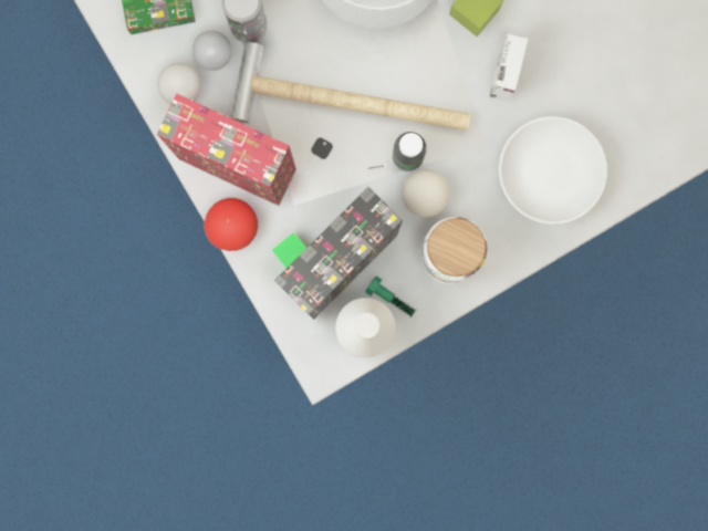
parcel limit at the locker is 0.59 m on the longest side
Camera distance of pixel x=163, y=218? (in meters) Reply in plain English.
2.6 m.

